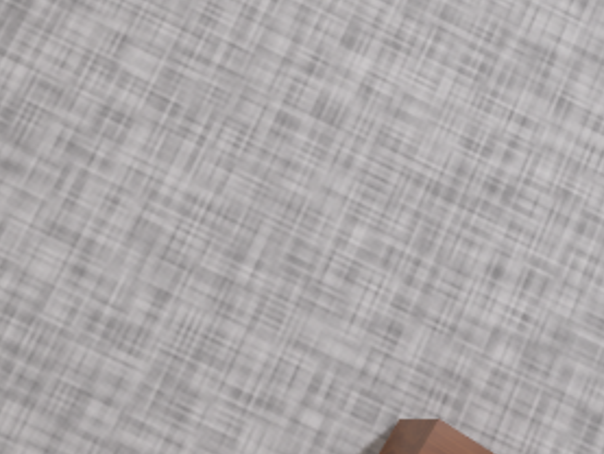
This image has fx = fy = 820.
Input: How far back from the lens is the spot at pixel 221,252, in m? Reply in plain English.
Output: Along the camera's viewing axis, the spot at pixel 221,252 is 0.278 metres out.
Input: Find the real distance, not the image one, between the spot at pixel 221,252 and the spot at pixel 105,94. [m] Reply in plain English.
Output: Going straight from the spot at pixel 221,252 to the spot at pixel 105,94 covers 0.067 metres.
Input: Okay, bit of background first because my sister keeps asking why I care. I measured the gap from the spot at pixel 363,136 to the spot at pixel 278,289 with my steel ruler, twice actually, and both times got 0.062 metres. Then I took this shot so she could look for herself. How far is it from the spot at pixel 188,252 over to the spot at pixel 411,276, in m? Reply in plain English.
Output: Measured in 3D, the distance from the spot at pixel 188,252 to the spot at pixel 411,276 is 0.077 metres.
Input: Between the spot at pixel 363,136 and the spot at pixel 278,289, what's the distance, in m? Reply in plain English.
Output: A straight line from the spot at pixel 363,136 to the spot at pixel 278,289 would be 0.062 metres long.
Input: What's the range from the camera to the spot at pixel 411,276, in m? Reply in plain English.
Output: Relative to the camera, the spot at pixel 411,276 sits at a depth of 0.283 metres.
